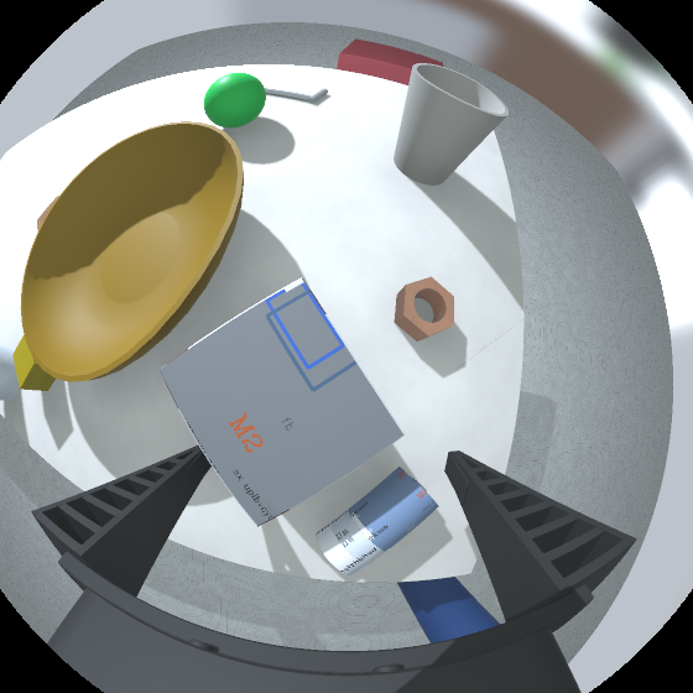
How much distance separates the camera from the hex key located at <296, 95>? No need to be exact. ~18 centimeters
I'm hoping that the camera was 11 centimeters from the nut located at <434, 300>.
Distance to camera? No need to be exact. ~16 centimeters
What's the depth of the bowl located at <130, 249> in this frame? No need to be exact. ~14 centimeters
